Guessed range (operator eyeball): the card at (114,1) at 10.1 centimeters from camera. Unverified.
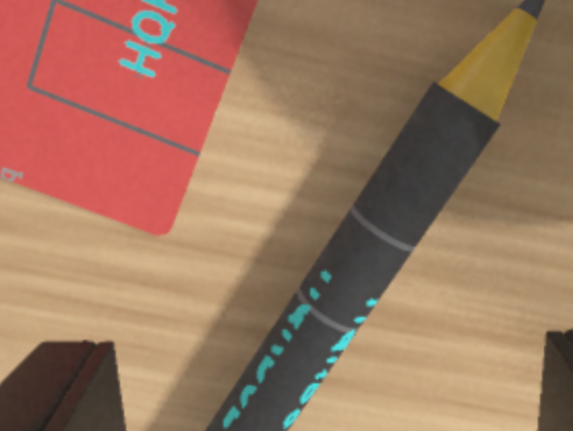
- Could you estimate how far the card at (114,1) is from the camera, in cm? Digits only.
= 13.5
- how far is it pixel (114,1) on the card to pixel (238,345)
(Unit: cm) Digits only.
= 8.3
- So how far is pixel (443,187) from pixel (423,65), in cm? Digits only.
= 2.8
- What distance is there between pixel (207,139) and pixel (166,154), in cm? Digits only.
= 1
